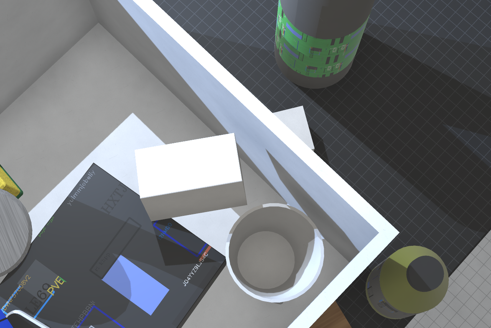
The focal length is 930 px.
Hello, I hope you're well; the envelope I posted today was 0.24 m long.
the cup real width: 0.09 m.
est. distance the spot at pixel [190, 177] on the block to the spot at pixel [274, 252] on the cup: 0.16 m.
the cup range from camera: 0.93 m.
